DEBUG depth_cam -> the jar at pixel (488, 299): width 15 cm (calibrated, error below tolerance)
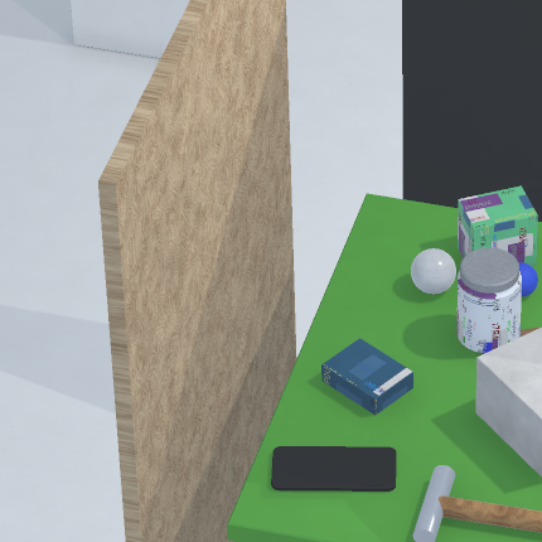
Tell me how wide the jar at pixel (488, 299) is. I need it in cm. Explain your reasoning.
Actual span ≈ 15.0 cm (as stated)
No estimate is needed, so the answer is 15.0 cm.
